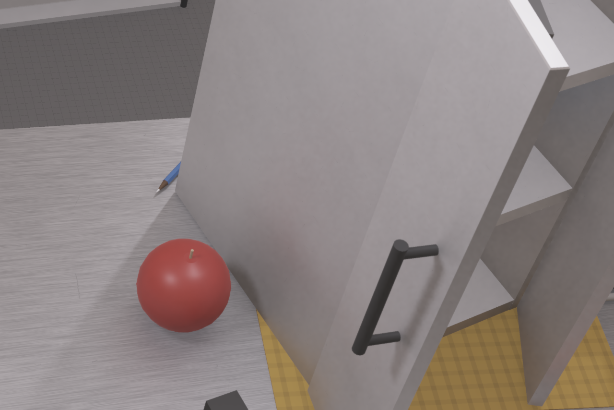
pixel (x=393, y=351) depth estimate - 41 inches
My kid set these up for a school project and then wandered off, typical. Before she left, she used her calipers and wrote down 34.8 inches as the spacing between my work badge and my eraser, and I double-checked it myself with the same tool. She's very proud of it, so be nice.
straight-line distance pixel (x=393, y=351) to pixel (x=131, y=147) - 17.7 inches
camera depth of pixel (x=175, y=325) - 47.4 inches
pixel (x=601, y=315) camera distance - 53.8 inches
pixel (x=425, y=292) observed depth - 38.6 inches
